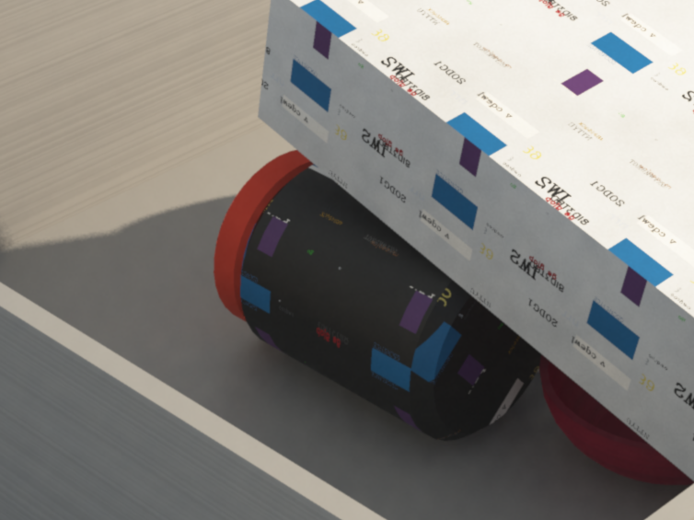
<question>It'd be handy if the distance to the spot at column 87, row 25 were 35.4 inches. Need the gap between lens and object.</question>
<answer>34.4 inches</answer>
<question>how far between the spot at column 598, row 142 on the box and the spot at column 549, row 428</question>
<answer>5.3 inches</answer>
